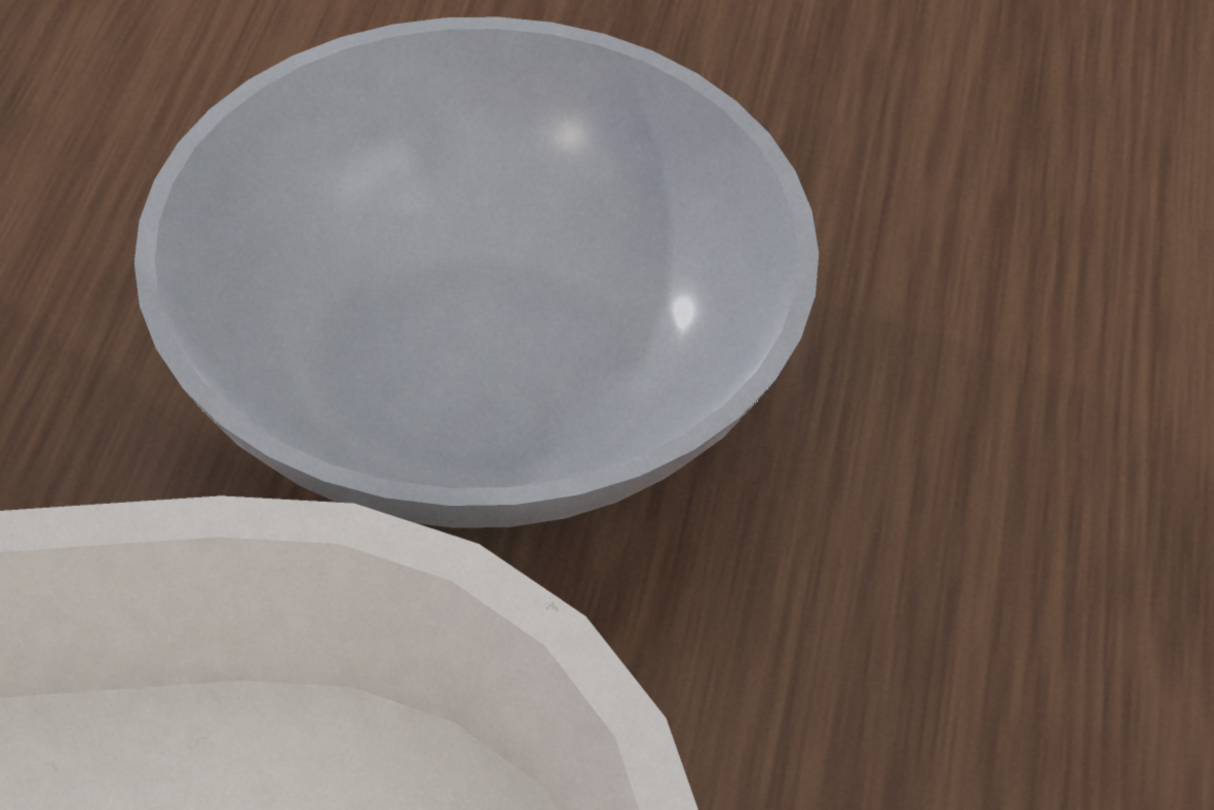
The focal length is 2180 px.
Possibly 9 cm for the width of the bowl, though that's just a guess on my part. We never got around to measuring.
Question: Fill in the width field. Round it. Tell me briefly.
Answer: Just about 10 cm.

